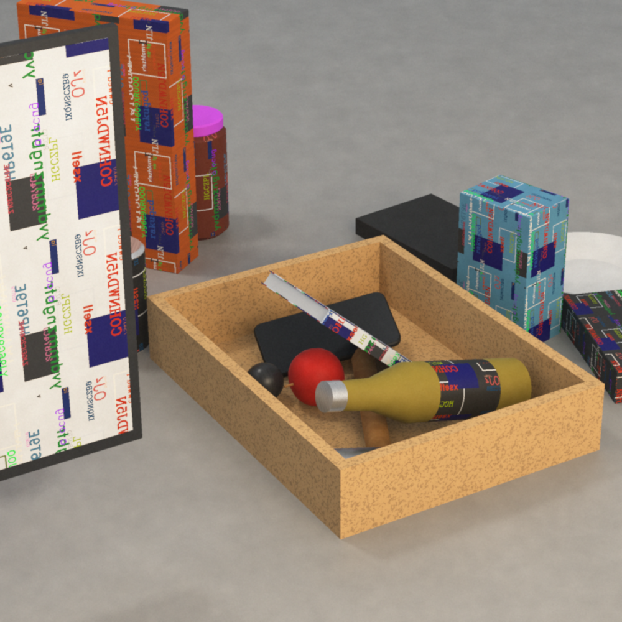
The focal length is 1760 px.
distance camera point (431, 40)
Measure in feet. 9.4
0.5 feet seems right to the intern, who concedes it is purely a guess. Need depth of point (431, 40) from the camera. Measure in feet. 9.4
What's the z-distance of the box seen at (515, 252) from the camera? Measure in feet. 6.2
